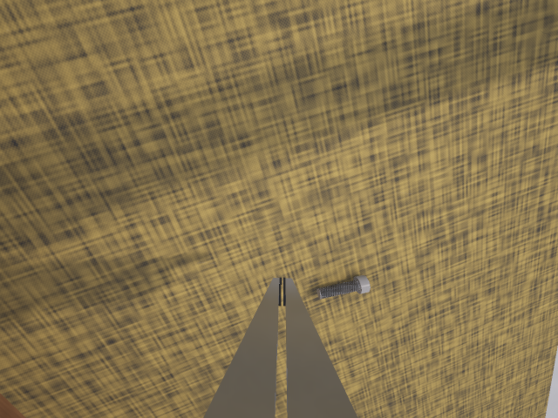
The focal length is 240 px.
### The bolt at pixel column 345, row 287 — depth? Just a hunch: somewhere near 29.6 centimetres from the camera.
approximately 21.5 centimetres

